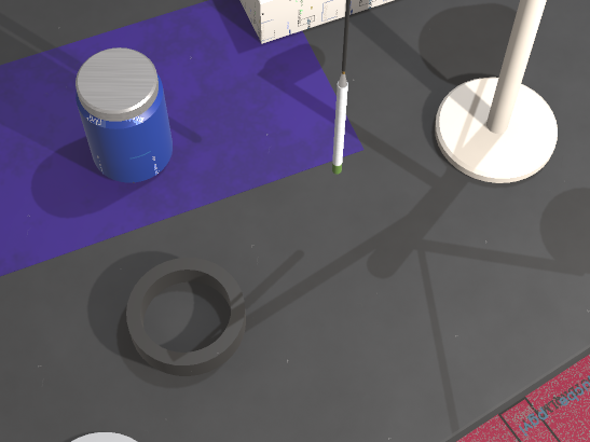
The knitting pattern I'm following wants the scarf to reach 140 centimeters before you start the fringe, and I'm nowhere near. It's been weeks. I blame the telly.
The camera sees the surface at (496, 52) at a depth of 108.5 centimeters.
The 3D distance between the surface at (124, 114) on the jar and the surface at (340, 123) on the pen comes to 19 centimeters.
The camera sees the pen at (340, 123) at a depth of 84.6 centimeters.
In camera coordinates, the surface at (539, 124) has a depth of 102.7 centimeters.
